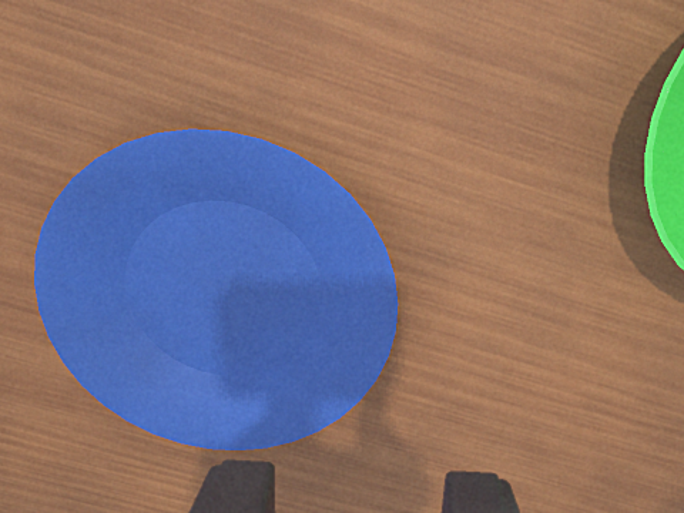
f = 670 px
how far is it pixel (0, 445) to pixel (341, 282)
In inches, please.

9 inches

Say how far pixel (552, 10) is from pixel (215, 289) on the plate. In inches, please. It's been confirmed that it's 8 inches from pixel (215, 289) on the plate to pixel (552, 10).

8 inches

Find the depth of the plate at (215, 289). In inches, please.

13 inches

